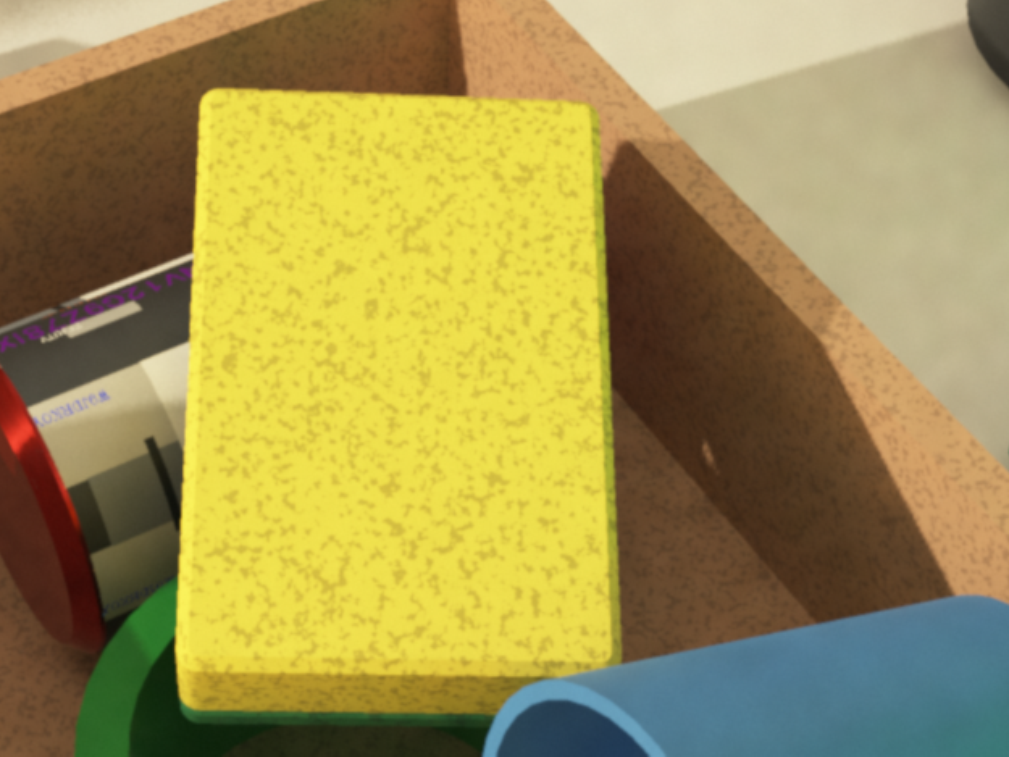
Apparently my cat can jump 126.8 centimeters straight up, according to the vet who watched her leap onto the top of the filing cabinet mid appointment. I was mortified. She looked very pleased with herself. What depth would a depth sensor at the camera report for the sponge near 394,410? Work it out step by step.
Physical span ≈ 11.5 cm
Opposite edges: (397, 725), (405, 96)
Apparent span = √((405 − 397)² + (725 − 96)²) = 629 px
Focal length ≈ 2470 px
Depth = focal length × physical span / apparent span = 2470 × 11.5 / 629 = 45.2 cm
